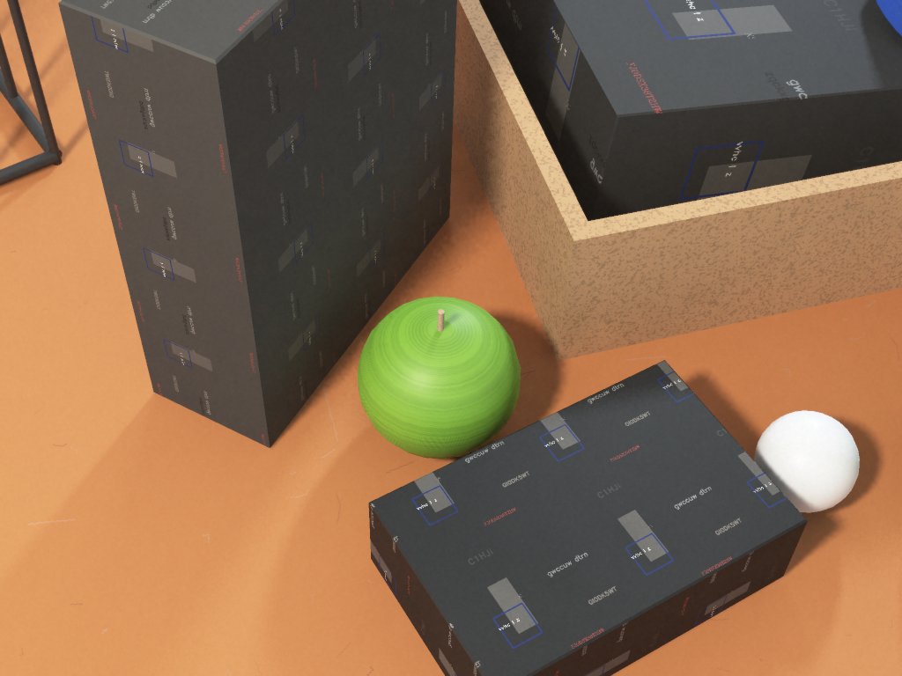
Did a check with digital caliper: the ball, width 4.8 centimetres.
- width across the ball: 4.8 centimetres
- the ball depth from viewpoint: 61.9 centimetres
